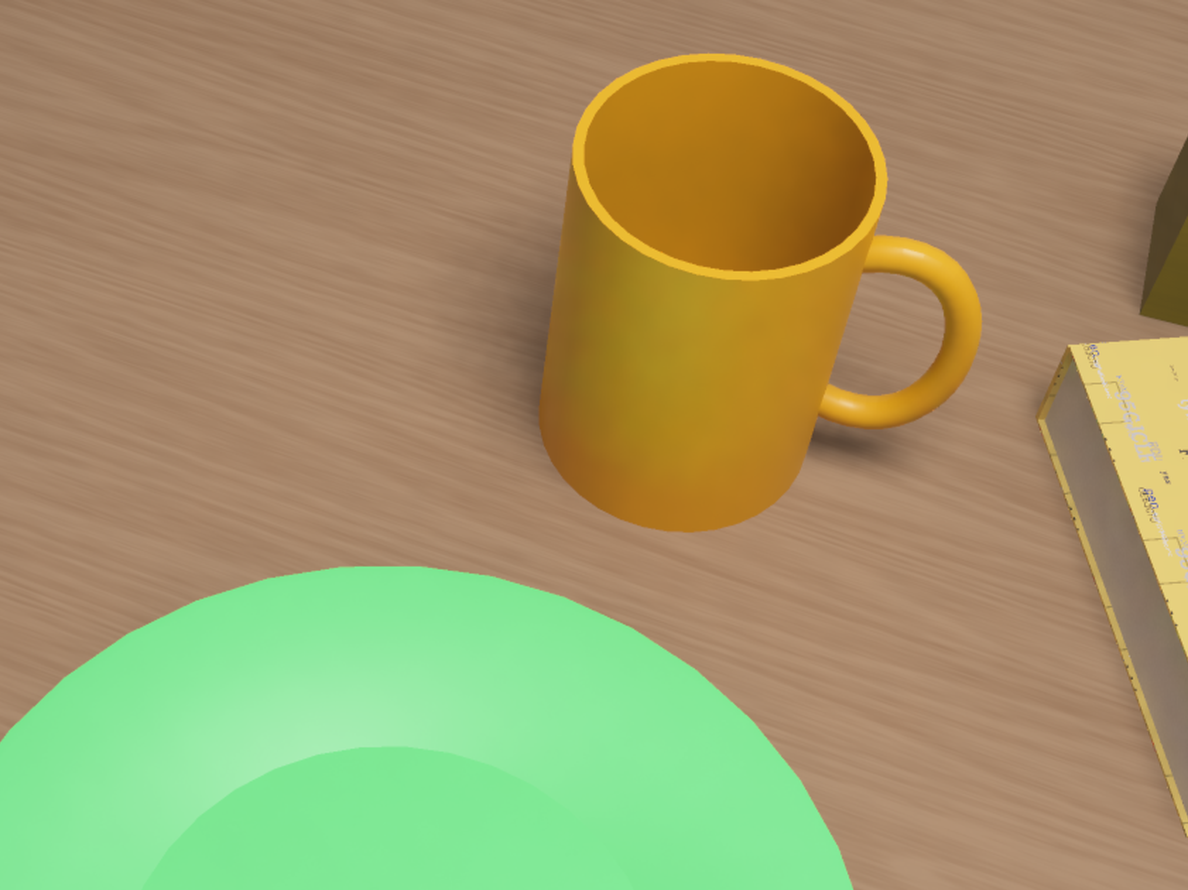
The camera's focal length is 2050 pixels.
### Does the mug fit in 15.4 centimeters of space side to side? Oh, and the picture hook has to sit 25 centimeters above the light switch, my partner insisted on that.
yes

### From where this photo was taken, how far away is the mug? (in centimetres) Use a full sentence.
The camera sees the mug at a depth of 54 centimeters.

